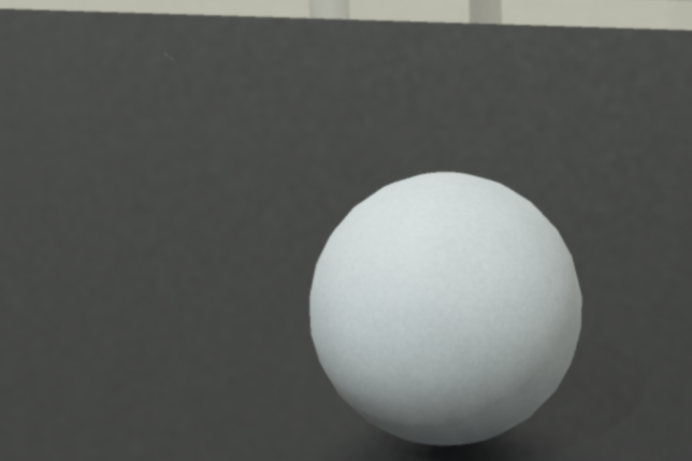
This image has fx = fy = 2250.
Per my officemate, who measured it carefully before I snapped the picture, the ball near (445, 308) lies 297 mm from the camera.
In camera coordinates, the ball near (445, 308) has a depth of 297 mm.
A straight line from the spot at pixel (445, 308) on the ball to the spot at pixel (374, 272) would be 11 mm long.
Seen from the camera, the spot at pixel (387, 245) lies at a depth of 302 mm.
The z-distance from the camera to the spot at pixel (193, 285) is 386 mm.
